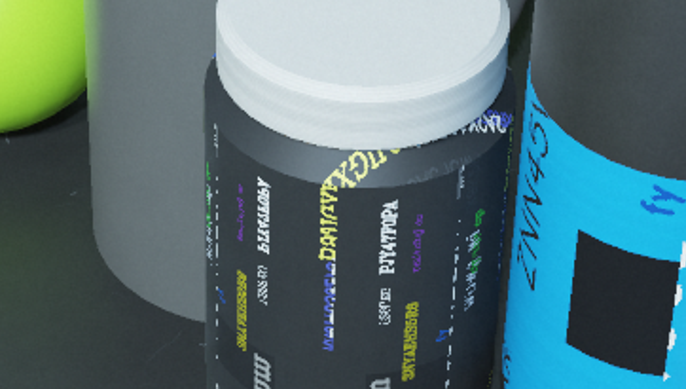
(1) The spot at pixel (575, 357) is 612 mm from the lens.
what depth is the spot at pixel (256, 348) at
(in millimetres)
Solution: The scene depth at the spot at pixel (256, 348) is 649 mm.
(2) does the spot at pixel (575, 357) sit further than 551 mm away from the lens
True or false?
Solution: True
